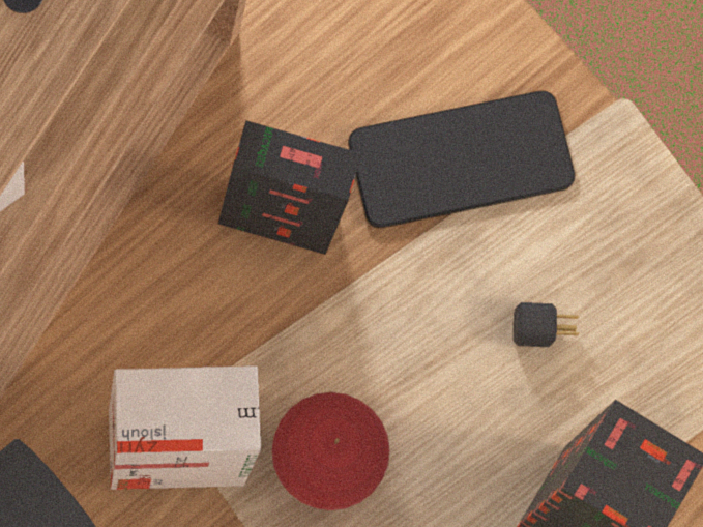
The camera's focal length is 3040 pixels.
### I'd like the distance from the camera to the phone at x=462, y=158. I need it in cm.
Approximately 226 cm

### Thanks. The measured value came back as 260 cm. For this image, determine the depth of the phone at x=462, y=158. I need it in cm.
260 cm

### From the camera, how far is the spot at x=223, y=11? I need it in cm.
Approximately 253 cm

